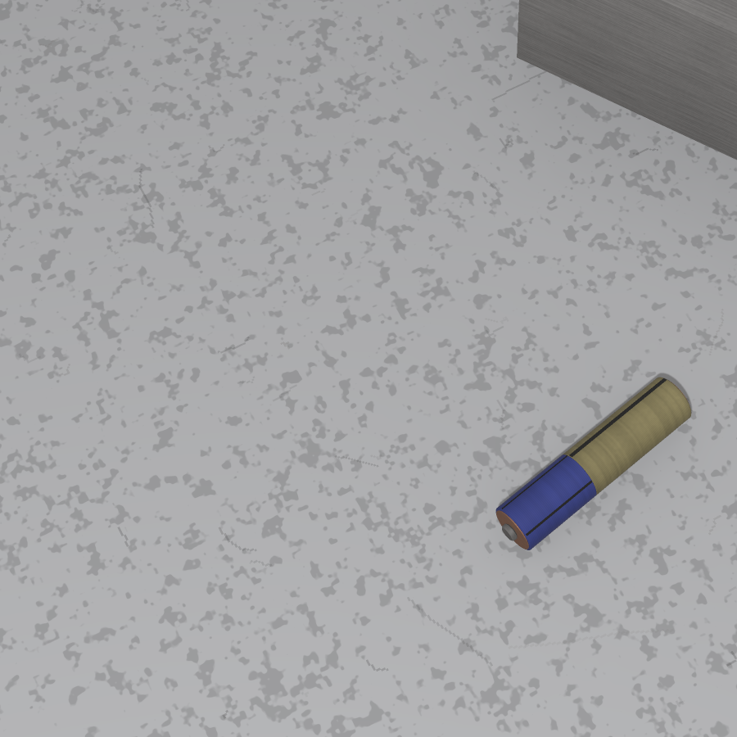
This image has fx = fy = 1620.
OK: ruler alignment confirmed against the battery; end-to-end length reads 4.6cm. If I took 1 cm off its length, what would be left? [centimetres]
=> 3.6 cm
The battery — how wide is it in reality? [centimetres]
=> About 1 cm
